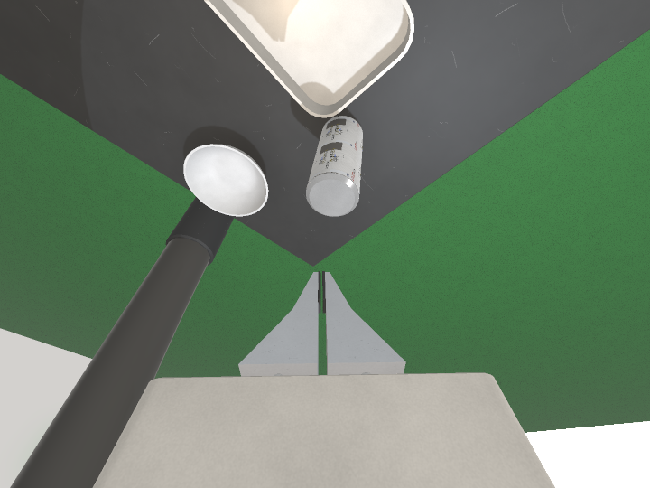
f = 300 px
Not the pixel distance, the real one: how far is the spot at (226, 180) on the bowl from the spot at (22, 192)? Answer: 195.9 centimeters or so.
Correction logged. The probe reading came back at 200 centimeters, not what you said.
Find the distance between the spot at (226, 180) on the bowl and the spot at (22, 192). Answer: From what you told me, 200 centimeters.
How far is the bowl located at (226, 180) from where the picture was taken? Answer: Depth: 46.6 centimeters.
